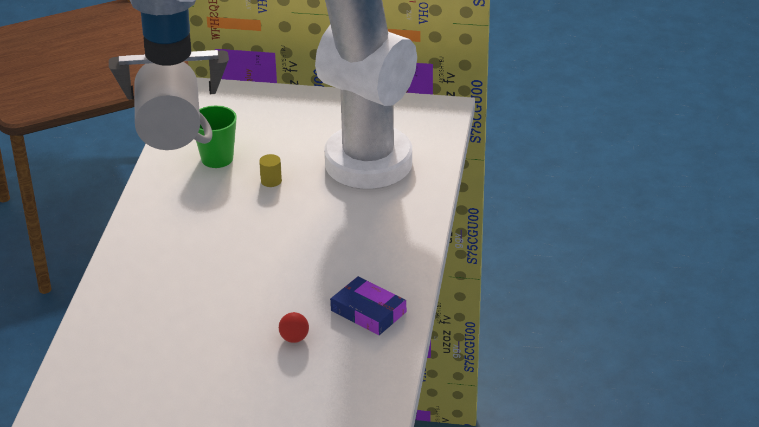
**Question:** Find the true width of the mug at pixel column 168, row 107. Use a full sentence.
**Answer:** The width of the mug at pixel column 168, row 107 is 0.08 m.

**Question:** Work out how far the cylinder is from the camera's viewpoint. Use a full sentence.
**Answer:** The camera sees the cylinder at a depth of 2.41 m.

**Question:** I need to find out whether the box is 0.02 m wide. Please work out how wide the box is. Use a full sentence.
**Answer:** Edge to edge, the box spans 0.09 m.

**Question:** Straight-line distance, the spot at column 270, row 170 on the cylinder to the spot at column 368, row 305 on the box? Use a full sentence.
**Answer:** The 3D distance between the spot at column 270, row 170 on the cylinder and the spot at column 368, row 305 on the box comes to 0.34 m.

